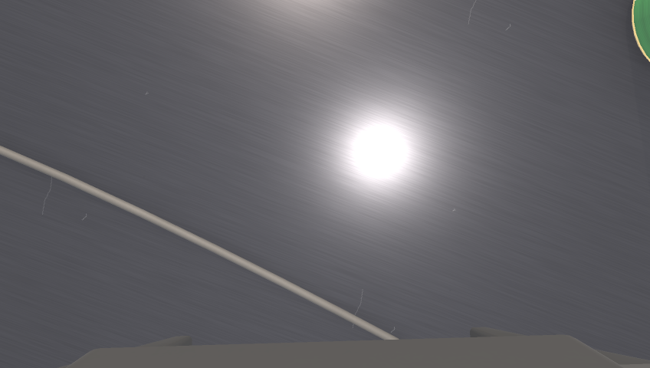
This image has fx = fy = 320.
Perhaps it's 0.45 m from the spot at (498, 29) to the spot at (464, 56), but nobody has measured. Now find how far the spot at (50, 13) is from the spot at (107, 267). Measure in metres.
0.139 m

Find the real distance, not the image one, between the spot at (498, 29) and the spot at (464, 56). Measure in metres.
0.024 m

